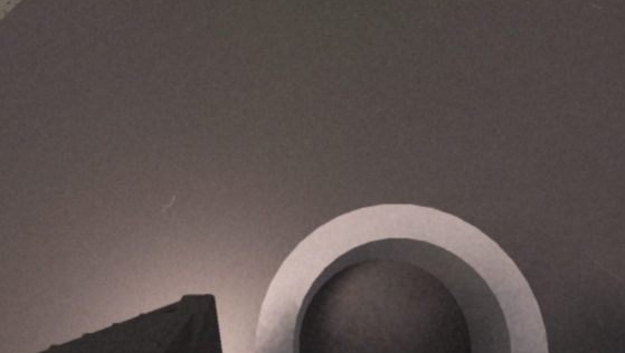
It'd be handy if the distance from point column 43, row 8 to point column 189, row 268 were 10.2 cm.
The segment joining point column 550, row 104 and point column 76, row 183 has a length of 23.6 cm.
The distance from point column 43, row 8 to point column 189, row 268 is 16.1 cm.
